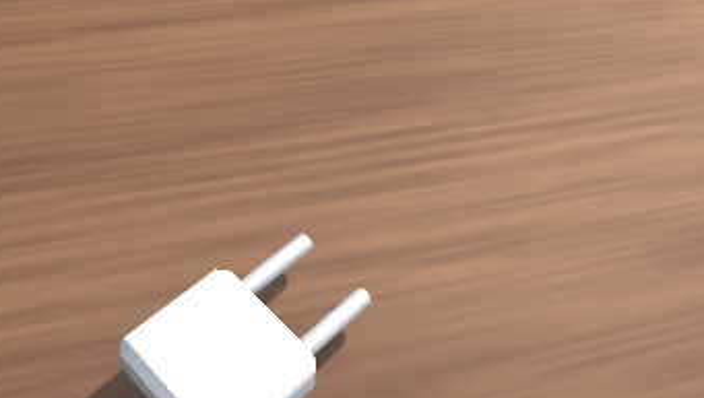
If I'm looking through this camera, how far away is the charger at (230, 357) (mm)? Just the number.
156
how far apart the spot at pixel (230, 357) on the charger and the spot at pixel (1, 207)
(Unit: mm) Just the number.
73
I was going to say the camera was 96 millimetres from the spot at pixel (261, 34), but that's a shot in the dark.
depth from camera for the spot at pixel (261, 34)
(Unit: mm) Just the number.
227
